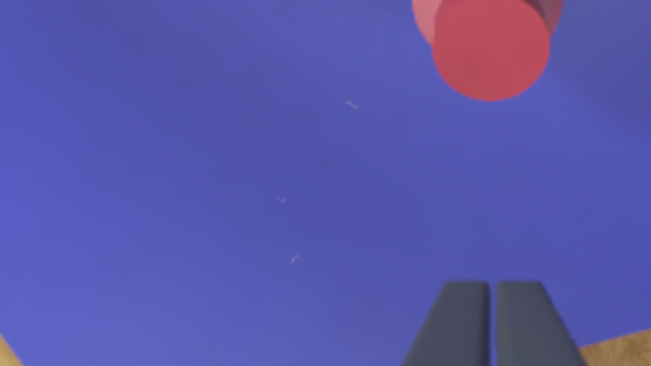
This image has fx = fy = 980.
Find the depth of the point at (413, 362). 125 mm
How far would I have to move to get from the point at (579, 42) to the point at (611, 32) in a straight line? 12 mm
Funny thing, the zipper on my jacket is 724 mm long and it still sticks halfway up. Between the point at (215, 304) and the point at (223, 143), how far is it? 82 mm
